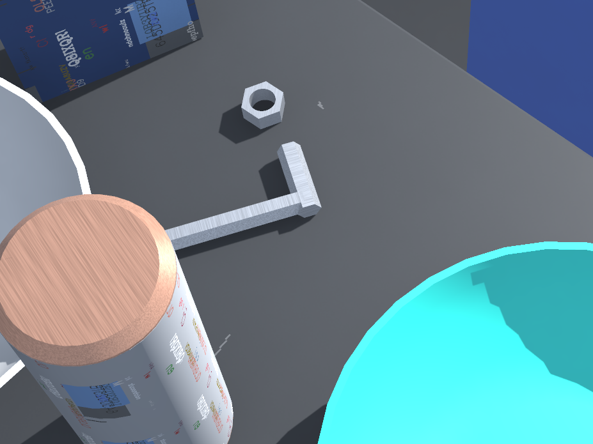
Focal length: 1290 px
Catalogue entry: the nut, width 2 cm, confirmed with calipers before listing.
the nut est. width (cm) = 2
